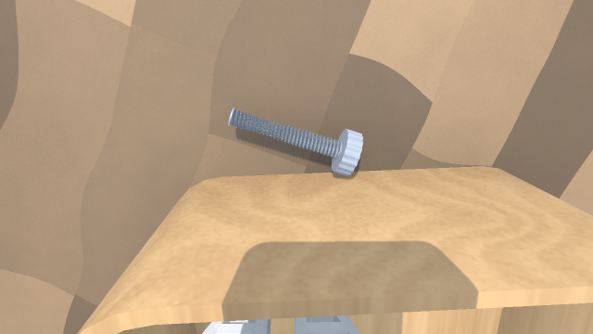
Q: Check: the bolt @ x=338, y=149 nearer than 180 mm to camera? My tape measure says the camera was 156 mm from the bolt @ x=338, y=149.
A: yes
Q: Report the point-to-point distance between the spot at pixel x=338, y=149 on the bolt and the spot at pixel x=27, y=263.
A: about 191 mm
